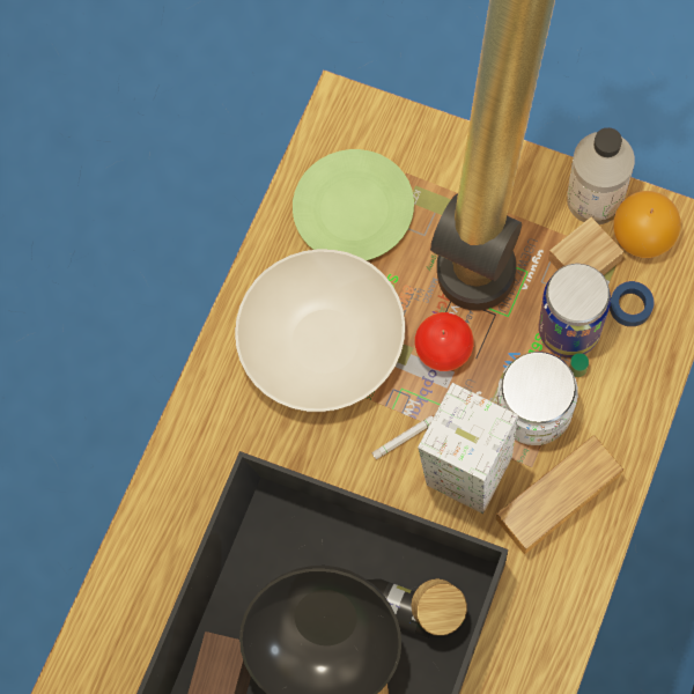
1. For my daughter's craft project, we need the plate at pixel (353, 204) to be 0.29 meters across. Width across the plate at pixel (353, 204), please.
0.15 meters, roughly.
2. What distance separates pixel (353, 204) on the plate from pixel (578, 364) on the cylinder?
They're about 0.34 meters apart.
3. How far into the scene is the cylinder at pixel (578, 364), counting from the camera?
It's about 1.41 meters away.
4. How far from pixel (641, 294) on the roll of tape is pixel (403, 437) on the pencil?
My estimate is 0.33 meters.
